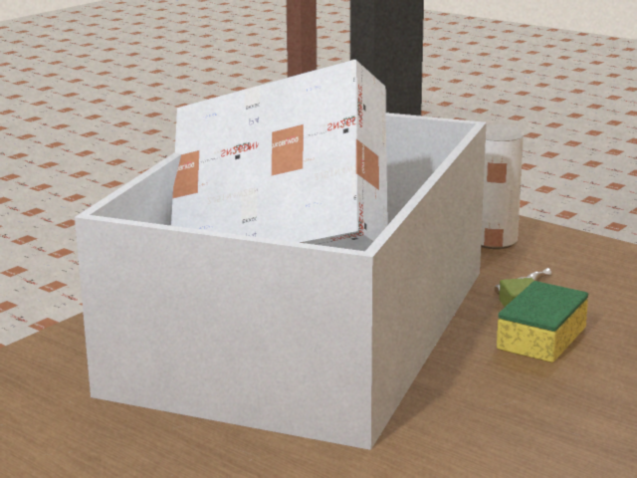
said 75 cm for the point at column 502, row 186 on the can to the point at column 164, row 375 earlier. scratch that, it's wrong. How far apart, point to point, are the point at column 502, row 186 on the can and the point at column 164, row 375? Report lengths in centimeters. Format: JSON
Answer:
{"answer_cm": 49}
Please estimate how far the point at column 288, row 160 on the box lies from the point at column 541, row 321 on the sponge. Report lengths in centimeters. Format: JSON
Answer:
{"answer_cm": 27.6}
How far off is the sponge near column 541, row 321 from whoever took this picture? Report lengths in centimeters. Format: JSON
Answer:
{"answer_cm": 112.2}
